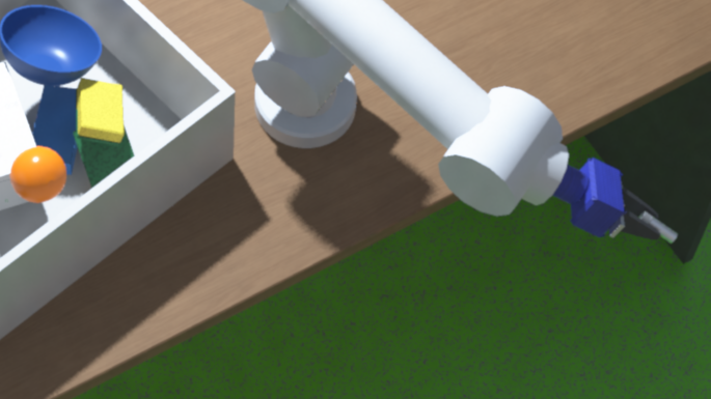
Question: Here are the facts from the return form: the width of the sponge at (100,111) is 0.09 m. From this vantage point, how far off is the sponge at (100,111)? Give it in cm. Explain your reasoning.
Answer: Real size = 9.0 cm (your figure)
Edges: (76, 111), (122, 111)
Size in the image = 122 - 76 = 46 px
Focal length ≈ 2080 px
Depth = focal length × real size / size in the image = 2080 × 9.0 / 46 = 407.0 cm
